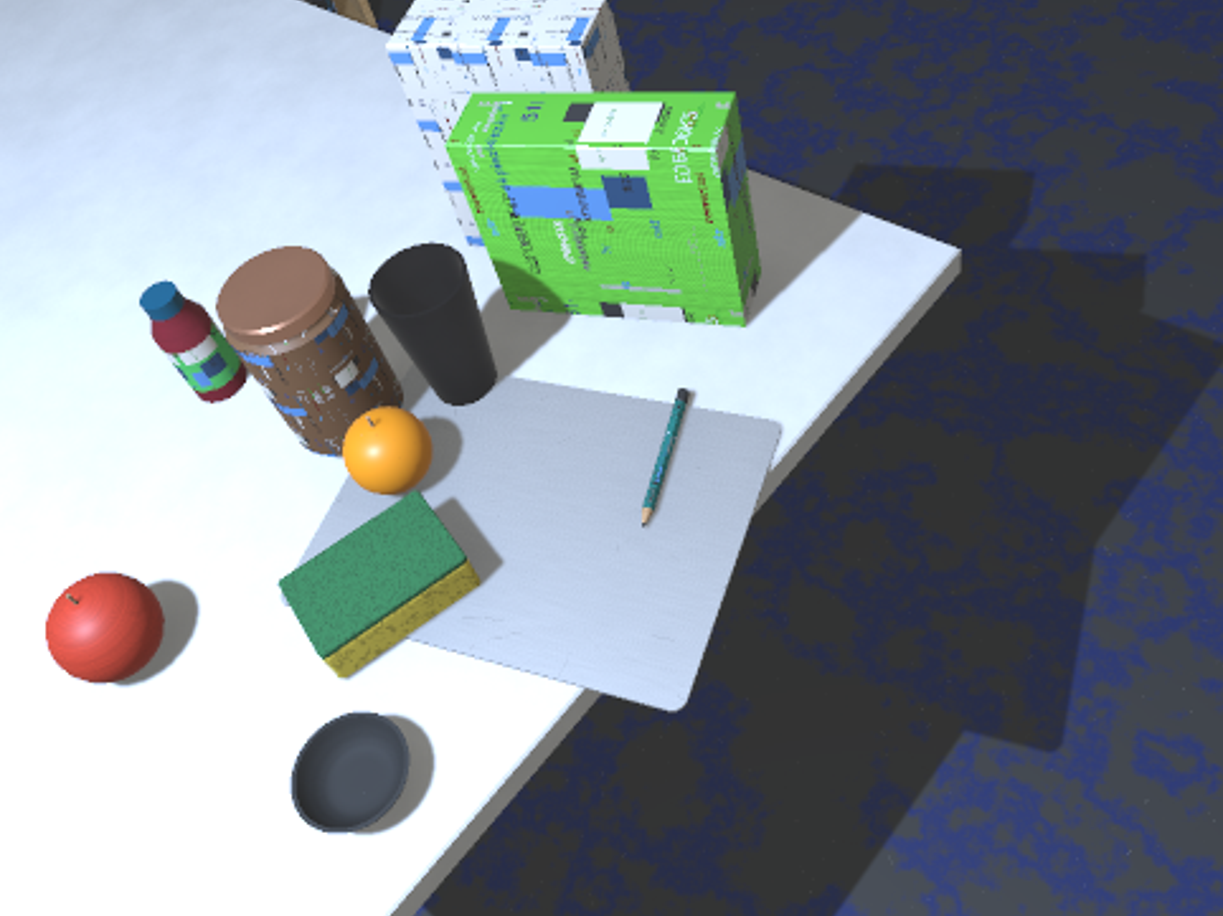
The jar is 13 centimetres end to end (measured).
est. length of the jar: 13 centimetres
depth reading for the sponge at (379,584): 72 centimetres
